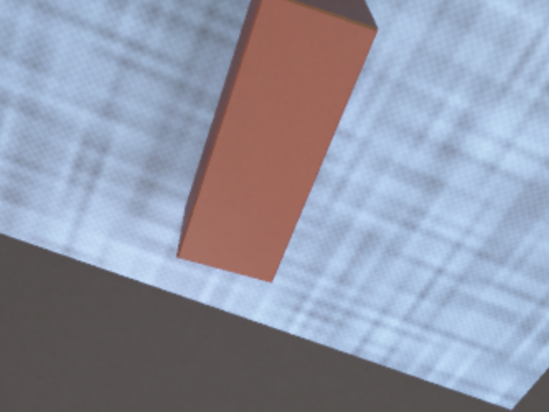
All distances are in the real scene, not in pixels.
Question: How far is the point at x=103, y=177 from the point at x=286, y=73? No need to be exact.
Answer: 7 cm

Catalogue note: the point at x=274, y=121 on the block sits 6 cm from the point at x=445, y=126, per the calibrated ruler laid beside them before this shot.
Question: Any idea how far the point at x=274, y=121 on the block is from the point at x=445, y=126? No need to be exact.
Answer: 6 cm

